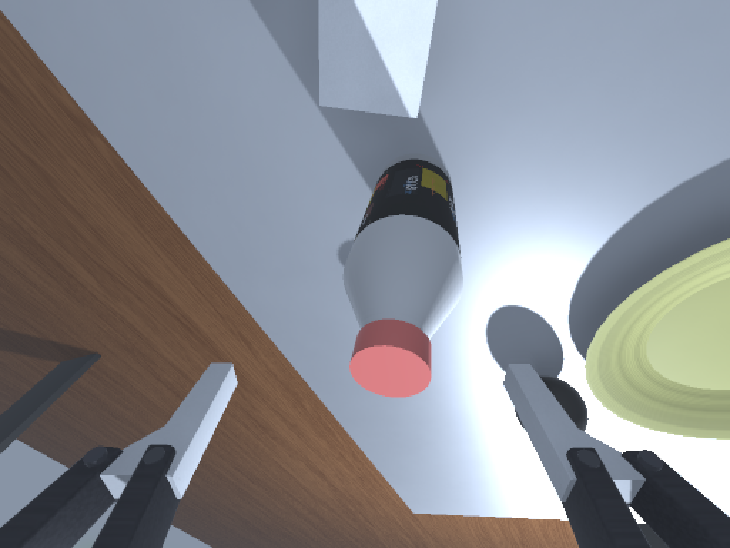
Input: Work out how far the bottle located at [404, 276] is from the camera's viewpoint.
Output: 13.1 centimeters
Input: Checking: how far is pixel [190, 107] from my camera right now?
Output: 24.5 centimeters
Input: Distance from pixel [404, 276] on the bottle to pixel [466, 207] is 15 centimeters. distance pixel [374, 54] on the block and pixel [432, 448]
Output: 51.3 centimeters
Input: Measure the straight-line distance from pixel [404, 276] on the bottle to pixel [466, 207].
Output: 15 centimeters
